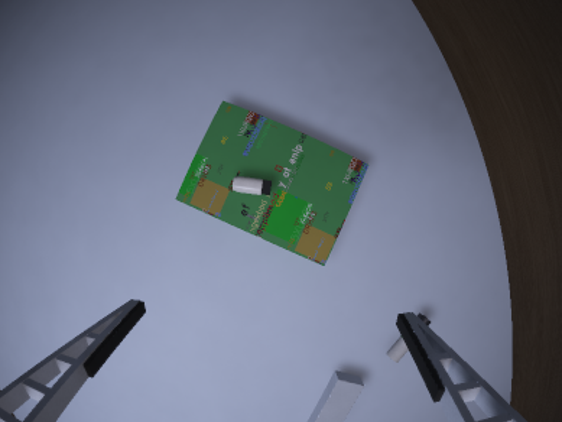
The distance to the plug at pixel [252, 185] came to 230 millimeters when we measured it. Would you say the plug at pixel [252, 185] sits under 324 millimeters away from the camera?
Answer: Yes.
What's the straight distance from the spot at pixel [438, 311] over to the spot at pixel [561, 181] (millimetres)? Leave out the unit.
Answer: 1053
